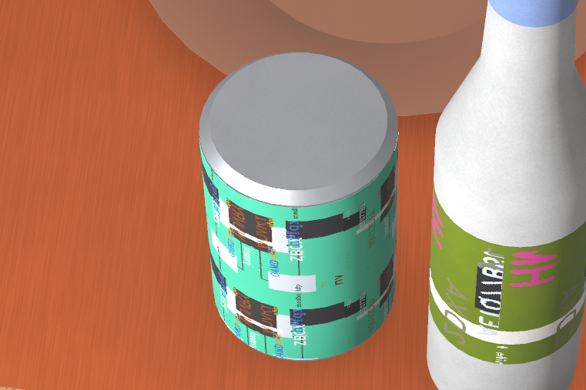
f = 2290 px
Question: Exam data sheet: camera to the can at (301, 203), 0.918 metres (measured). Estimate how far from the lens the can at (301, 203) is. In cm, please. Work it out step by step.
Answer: Depth = 91.8 cm, as given
So the depth is 91.8 cm.
